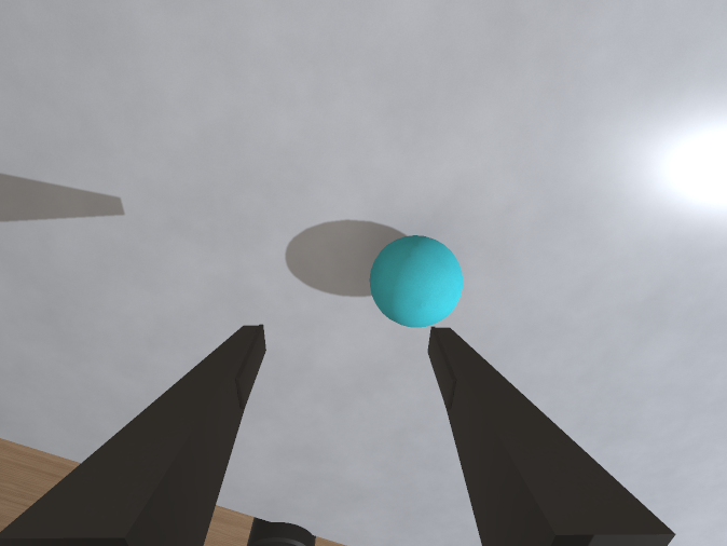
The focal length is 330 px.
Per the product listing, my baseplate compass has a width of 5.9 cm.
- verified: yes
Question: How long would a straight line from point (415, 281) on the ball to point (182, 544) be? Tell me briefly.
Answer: 16.7 cm

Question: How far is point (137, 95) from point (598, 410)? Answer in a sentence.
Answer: I'd say 49.7 cm.

